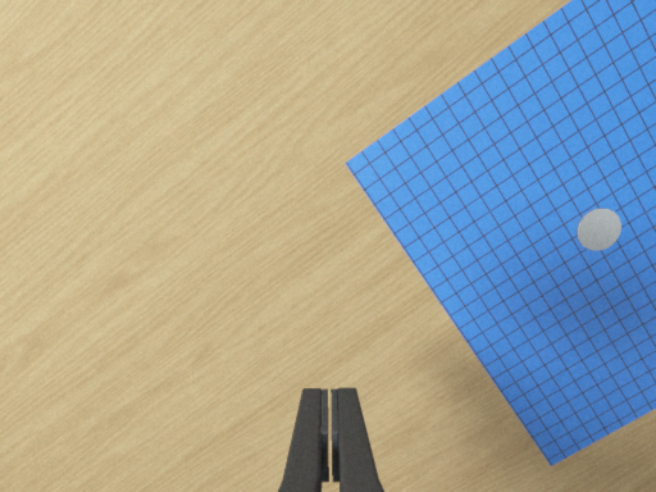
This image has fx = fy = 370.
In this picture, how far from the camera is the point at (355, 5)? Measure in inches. 7.3 in.
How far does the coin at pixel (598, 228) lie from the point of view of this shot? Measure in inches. 8.1 in.
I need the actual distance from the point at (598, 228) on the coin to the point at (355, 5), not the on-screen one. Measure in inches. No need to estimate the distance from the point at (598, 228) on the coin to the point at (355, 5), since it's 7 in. 7 in.
